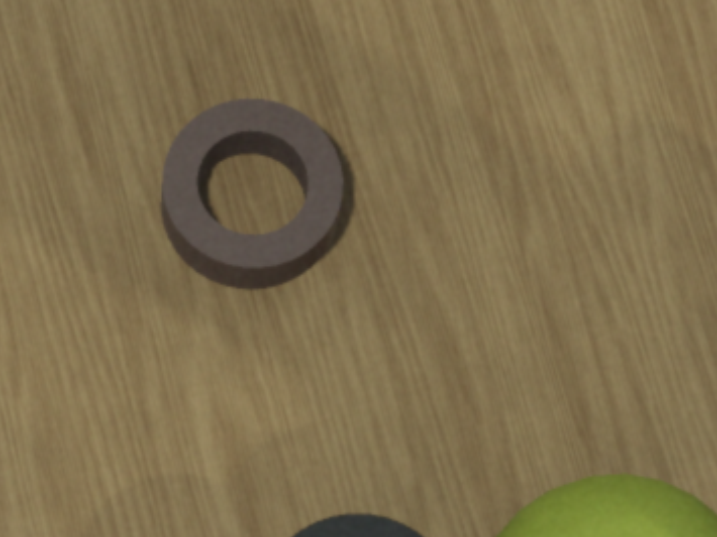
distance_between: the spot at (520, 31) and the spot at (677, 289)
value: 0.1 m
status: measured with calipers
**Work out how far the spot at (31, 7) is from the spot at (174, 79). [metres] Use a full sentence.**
Measured point to point, the spot at (31, 7) and the spot at (174, 79) are 0.05 m apart.

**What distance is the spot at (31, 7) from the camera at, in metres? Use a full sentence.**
The camera is separated from the spot at (31, 7) by 1.56 m.

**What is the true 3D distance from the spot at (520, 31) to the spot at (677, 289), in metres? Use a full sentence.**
A straight line from the spot at (520, 31) to the spot at (677, 289) would be 0.1 m long.

